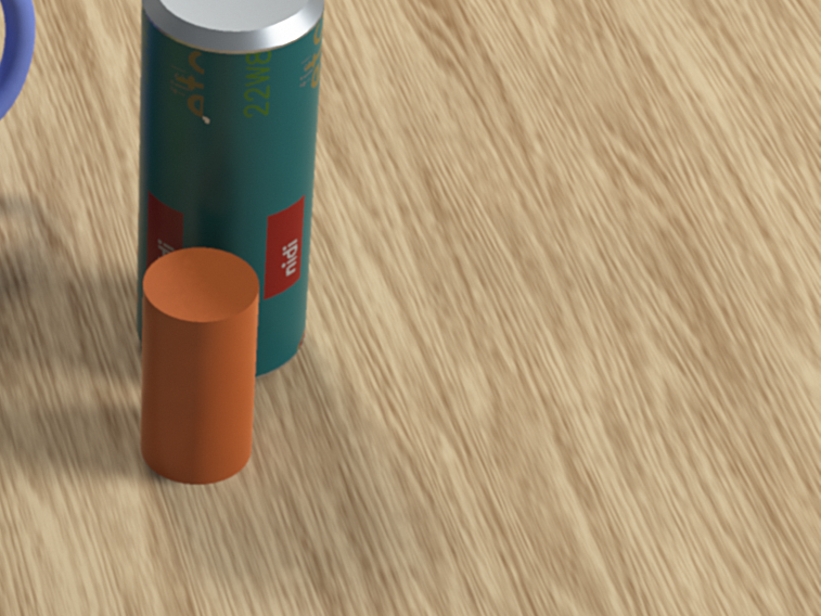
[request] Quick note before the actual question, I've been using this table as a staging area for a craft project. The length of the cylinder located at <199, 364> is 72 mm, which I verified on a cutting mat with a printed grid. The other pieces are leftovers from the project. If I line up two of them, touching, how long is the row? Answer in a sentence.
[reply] Going by the figure you gave, it's 144 mm.
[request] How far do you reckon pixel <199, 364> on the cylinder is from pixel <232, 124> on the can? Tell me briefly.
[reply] Straight line: 70 mm.
